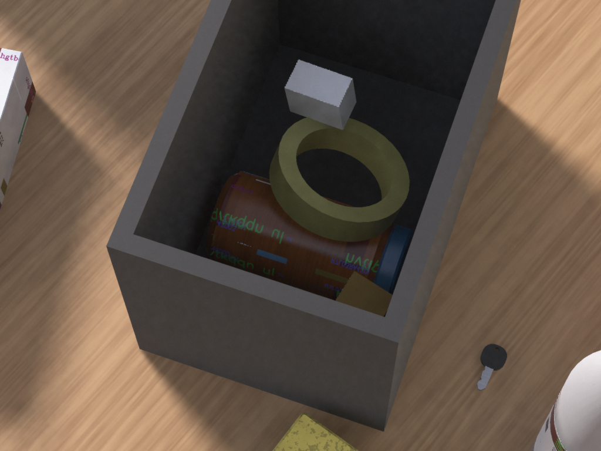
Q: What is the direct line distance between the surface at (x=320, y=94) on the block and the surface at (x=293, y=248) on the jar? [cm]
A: 11.7
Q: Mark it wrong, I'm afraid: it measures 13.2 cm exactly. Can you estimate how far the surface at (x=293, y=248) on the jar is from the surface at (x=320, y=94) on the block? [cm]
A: 13.2
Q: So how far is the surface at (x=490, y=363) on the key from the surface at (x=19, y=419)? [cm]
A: 41.2
